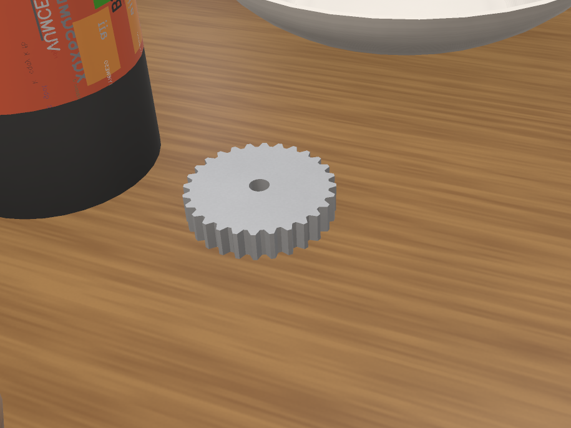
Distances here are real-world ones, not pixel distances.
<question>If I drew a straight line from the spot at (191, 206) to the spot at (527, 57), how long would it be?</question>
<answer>0.174 m</answer>
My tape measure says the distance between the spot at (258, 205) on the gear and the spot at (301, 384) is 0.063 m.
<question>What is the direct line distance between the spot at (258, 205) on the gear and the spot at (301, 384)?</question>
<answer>0.063 m</answer>
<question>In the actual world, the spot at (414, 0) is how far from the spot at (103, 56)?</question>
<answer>0.191 m</answer>
